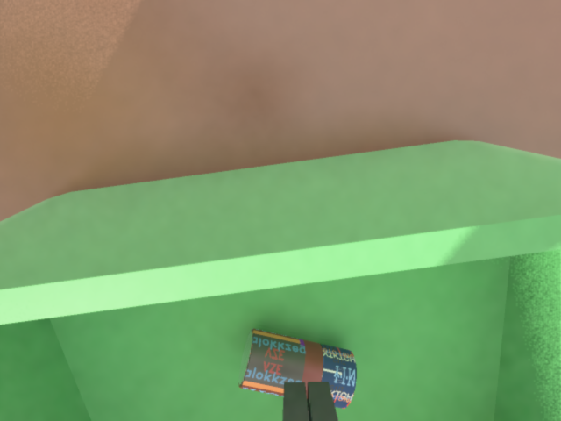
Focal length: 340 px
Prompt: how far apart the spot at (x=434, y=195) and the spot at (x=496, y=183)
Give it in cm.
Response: 1.7 centimetres

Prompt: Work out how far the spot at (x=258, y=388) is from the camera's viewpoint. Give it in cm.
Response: 15 centimetres

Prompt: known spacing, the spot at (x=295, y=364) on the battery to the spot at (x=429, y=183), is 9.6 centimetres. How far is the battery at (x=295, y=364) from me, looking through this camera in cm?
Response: 14.5 centimetres

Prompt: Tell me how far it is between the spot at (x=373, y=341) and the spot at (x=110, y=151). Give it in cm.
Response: 14.8 centimetres

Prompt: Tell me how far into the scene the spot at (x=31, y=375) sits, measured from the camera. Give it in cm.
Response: 14.2 centimetres

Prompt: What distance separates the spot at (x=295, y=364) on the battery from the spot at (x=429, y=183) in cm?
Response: 9.6 centimetres

